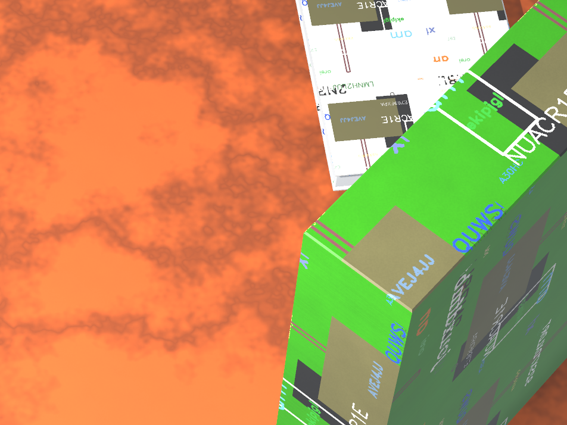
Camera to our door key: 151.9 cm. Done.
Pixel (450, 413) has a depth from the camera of 113.2 cm.
